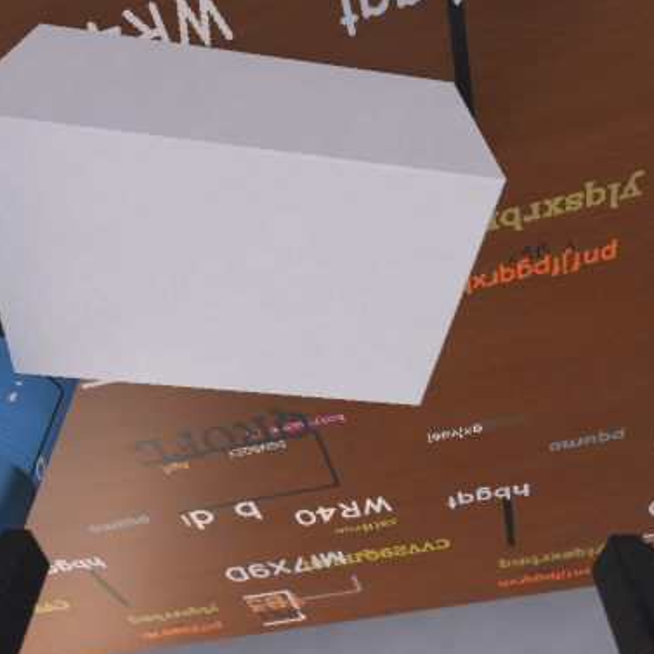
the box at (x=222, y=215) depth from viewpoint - 6.6 inches
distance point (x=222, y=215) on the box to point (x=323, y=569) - 13.8 inches
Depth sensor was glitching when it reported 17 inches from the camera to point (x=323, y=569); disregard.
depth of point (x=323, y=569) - 17.6 inches
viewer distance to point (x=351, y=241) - 6.9 inches
